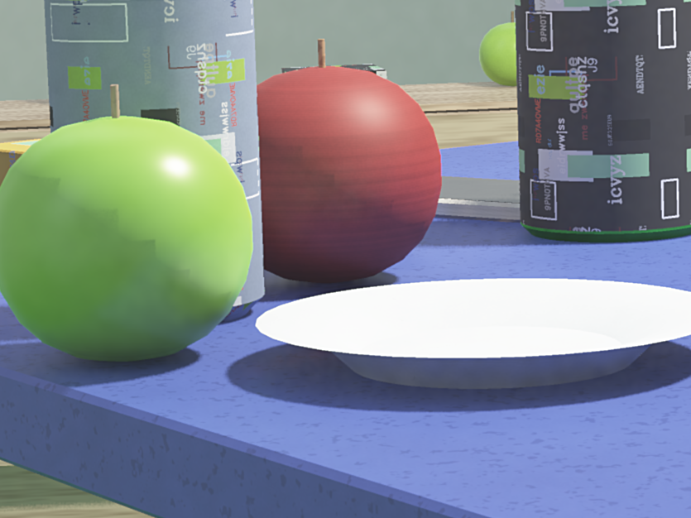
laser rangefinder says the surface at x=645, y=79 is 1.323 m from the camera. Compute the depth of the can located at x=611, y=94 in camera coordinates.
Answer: 1.323 m
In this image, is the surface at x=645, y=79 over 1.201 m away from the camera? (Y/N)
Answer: Y
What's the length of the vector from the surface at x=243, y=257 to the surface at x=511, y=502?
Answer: 0.262 m
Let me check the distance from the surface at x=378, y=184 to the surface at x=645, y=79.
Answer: 0.189 m
